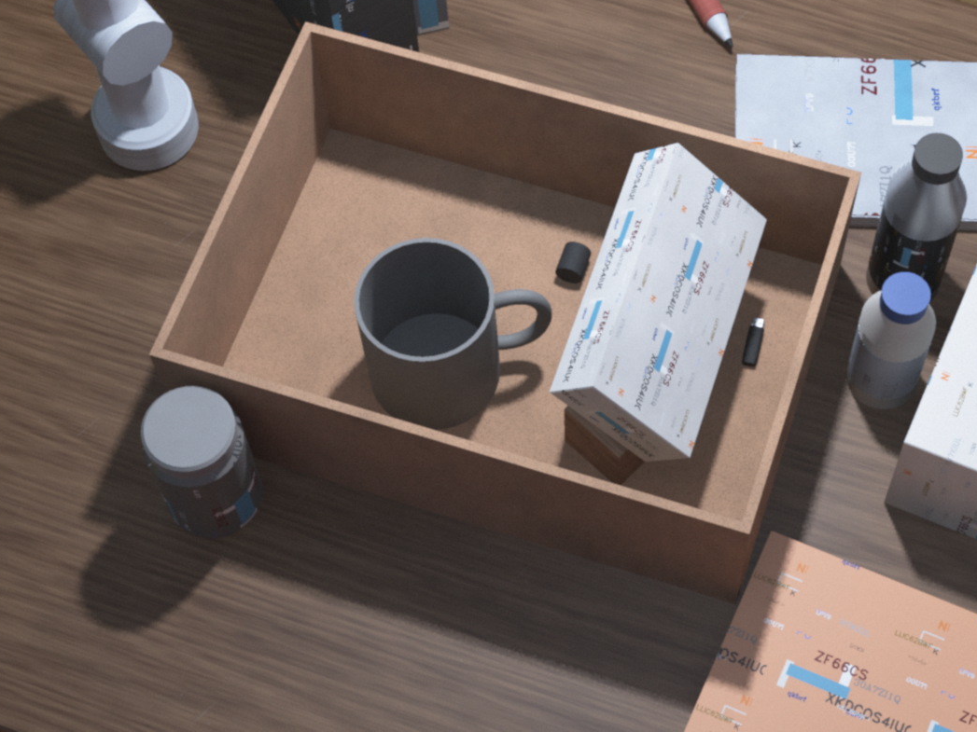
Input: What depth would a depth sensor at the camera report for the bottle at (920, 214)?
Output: 1.29 m
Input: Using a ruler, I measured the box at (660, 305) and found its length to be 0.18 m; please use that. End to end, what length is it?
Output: 0.18 m
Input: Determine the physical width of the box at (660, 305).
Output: 0.1 m
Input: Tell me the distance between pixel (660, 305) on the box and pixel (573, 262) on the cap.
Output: 0.14 m
